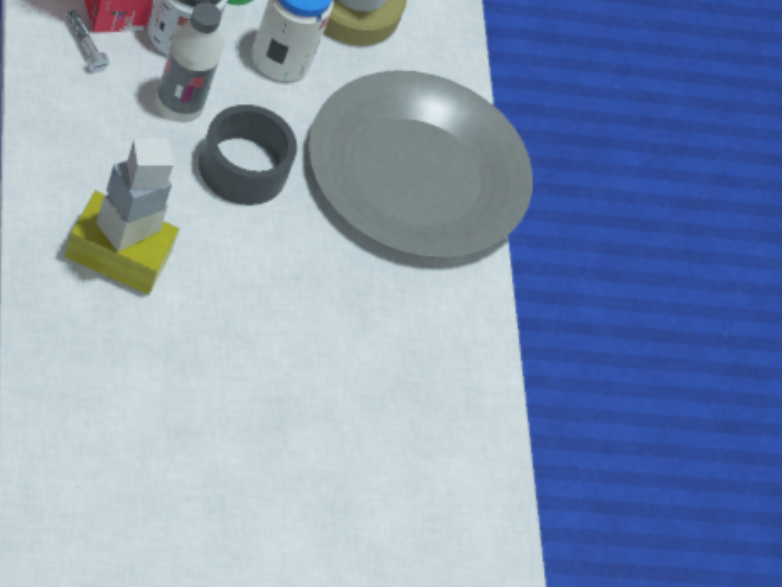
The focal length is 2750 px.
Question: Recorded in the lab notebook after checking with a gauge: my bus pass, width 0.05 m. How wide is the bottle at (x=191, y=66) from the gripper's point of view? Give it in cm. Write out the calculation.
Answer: Distance: about 281.4 cm
Edges: (169, 55), (214, 69)
Size in the image = sqrt((214 - 169)^2 + (69 - 55)^2) = 47 px
True size = distance * size in the image / focal length = 281.4 * 47 / 2750 = 4.8 cm
